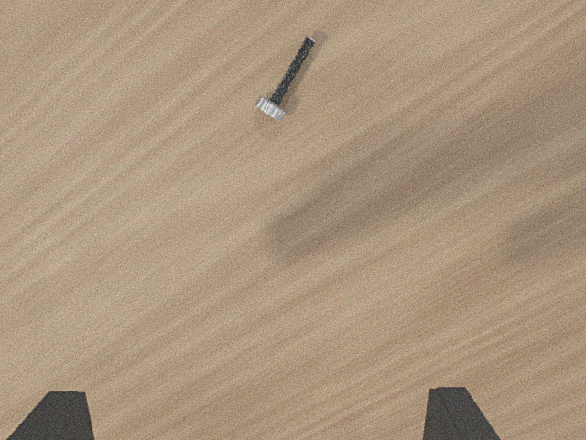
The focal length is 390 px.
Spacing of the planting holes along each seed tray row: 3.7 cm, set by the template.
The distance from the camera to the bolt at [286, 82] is 14.7 cm.
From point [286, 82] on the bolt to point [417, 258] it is 9.6 cm.
